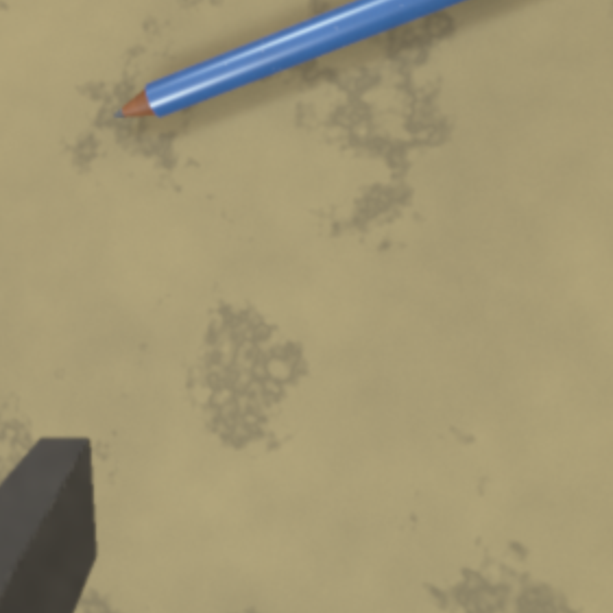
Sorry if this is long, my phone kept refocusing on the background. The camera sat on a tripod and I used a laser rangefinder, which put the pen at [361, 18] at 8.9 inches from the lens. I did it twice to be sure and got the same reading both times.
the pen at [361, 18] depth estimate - 8.9 inches
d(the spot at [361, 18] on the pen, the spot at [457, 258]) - 3 inches
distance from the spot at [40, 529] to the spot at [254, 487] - 6.3 inches
